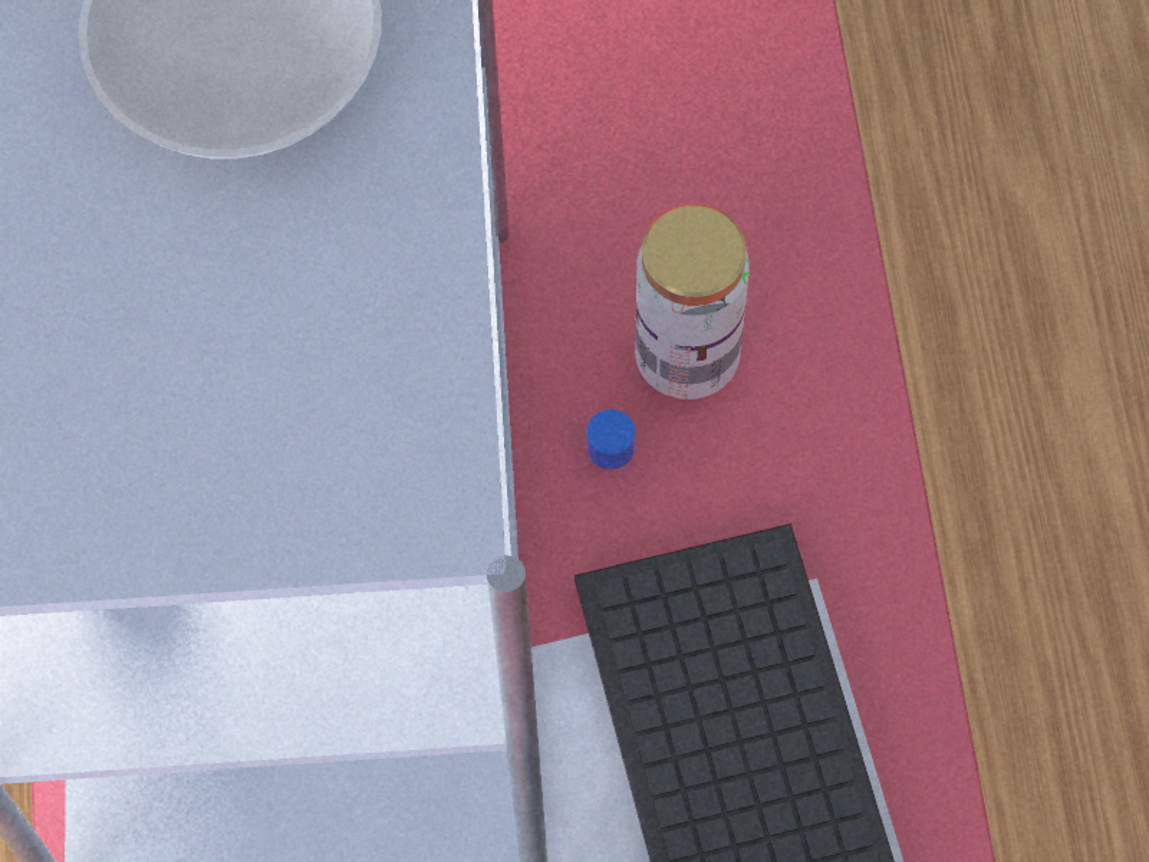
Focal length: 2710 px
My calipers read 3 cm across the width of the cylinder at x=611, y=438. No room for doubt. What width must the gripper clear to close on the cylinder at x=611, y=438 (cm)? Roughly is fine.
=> 3
